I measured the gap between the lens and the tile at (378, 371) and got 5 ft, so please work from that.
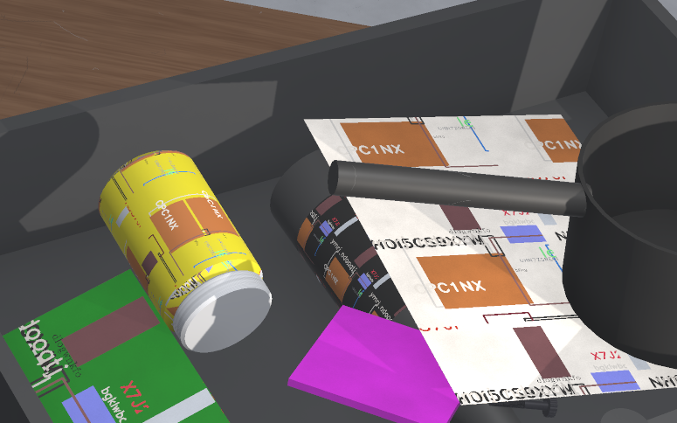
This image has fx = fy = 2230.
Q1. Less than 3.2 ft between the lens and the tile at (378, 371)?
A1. No

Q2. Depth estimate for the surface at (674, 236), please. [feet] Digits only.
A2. 5.5

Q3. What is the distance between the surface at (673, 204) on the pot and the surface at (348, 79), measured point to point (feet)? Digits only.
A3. 0.9

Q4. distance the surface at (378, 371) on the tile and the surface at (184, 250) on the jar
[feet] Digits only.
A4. 0.5

